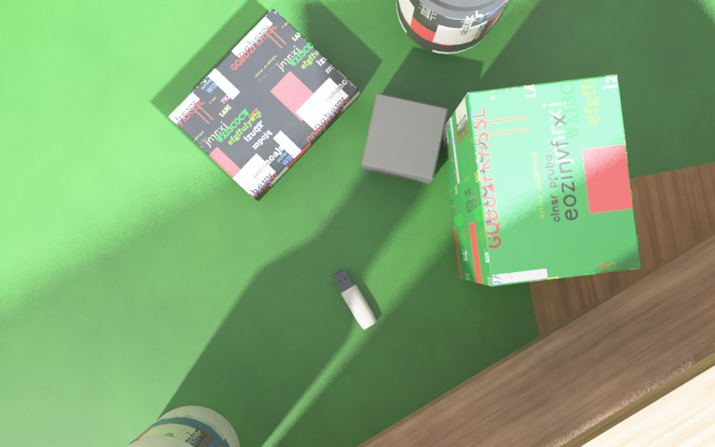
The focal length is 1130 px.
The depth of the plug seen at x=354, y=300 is 687 mm.
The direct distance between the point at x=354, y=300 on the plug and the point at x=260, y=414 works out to 92 mm.
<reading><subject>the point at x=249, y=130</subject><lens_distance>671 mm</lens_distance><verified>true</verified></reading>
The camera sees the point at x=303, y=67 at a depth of 672 mm.
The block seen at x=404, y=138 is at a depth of 656 mm.
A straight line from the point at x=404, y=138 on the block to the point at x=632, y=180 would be 151 mm long.
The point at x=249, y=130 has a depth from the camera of 671 mm.
